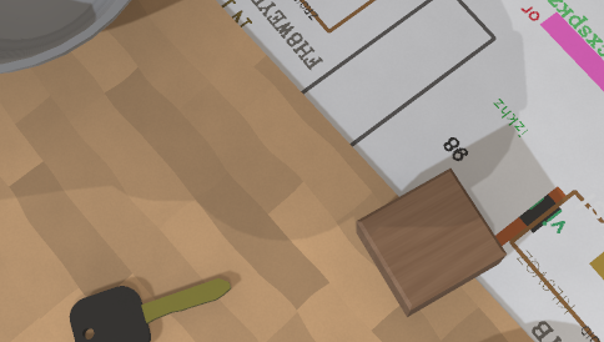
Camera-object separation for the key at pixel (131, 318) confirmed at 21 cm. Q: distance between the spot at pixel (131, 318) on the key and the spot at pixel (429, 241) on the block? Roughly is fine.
About 8 cm.
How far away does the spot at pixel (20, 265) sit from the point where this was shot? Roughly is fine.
About 22 cm.
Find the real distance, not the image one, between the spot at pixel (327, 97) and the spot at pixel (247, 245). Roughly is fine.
About 5 cm.
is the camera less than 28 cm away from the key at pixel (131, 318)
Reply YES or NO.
YES.
